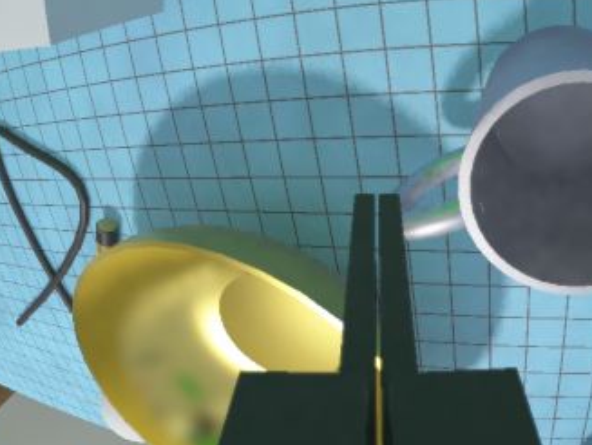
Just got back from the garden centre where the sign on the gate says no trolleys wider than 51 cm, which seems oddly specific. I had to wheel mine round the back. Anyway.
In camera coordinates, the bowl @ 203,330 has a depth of 33 cm.
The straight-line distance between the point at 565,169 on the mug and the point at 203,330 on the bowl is 23 cm.
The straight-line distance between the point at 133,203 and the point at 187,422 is 14 cm.
